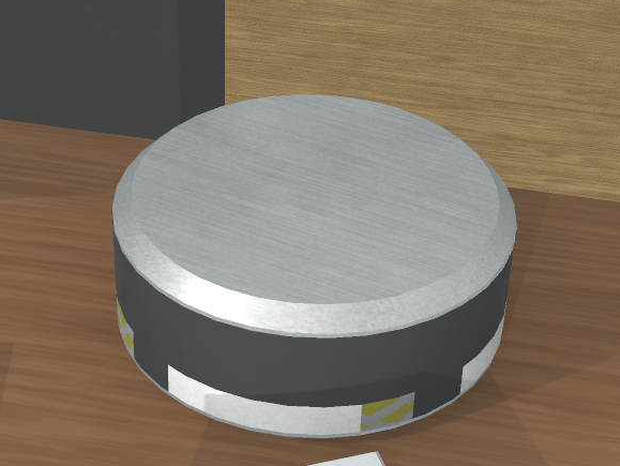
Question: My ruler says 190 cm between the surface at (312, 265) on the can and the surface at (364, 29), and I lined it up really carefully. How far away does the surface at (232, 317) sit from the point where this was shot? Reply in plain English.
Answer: Along the camera's viewing axis, the surface at (232, 317) is 33.6 cm out.

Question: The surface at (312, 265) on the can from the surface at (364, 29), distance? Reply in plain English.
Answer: Measured point to point, the surface at (312, 265) on the can and the surface at (364, 29) are 190 cm apart.

